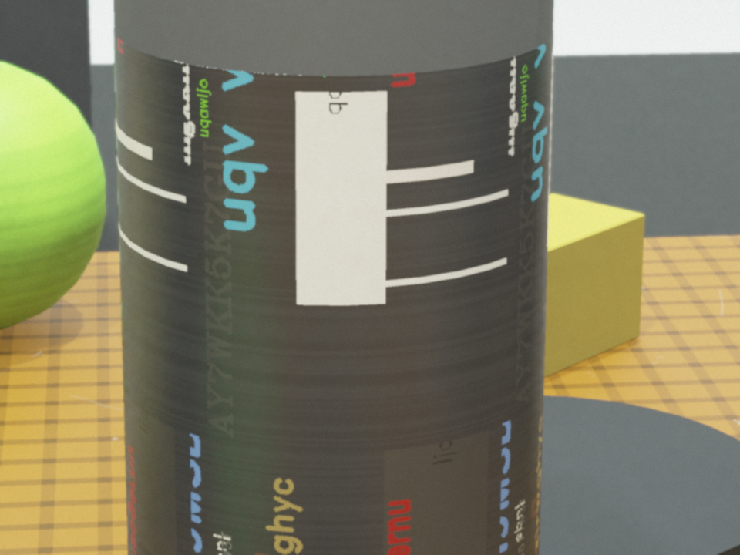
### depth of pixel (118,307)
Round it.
62 cm

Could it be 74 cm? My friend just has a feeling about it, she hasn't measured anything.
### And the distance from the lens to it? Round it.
62 cm

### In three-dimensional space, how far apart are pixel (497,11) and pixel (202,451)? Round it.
8 cm

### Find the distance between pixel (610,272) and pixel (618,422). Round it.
6 cm

